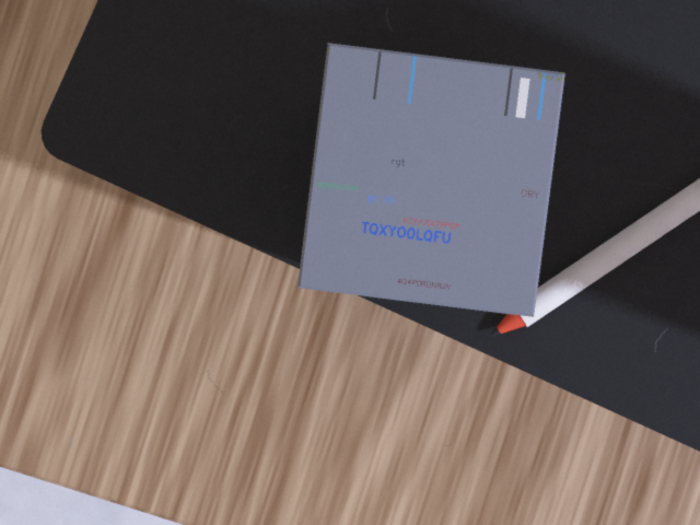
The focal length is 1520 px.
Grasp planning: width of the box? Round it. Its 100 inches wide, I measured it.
It looks closer to 3 inches, so I'd double-check that 100 inches.

